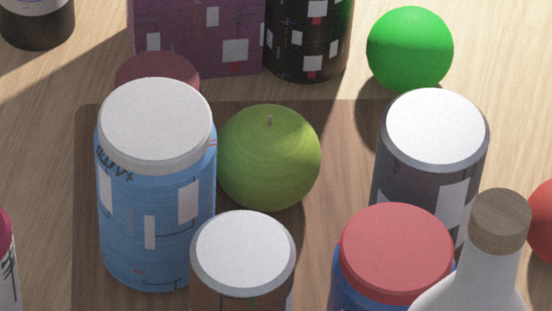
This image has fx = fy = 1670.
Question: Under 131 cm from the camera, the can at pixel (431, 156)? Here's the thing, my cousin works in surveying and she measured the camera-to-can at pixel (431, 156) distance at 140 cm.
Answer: No.

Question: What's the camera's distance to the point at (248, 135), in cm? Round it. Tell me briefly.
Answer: The point at (248, 135) sits 147 cm from the camera.

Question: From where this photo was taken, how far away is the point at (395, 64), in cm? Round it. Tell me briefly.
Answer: The point at (395, 64) sits 157 cm from the camera.

